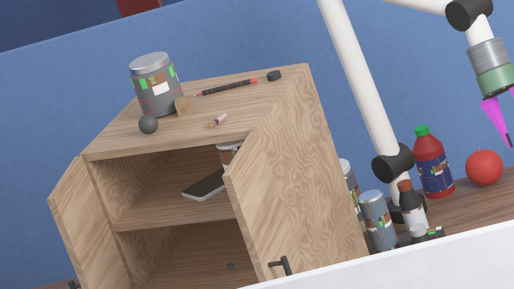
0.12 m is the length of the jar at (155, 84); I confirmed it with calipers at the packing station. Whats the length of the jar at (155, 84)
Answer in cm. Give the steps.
Physical size ≈ 12.0 cm (as stated)
There's nothing to calculate: the length is 12.0 cm.
